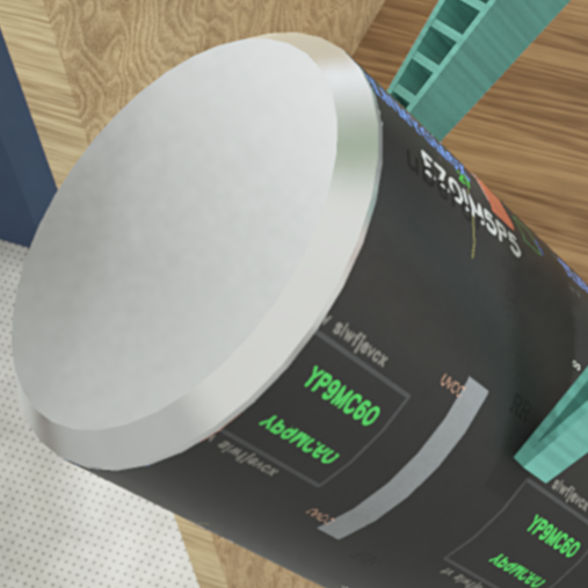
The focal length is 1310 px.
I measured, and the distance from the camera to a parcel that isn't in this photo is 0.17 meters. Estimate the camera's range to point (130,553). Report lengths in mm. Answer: 1458 mm.
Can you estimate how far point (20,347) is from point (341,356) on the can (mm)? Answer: 58 mm.
